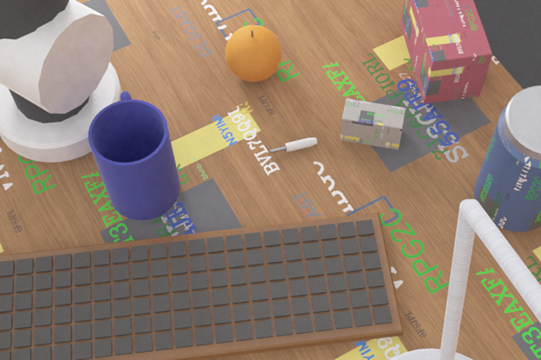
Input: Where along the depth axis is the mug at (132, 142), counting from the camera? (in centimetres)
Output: 90.6 cm
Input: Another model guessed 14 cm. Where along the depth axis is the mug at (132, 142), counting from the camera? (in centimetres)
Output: 90.6 cm
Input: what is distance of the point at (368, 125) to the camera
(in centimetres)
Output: 91.3 cm
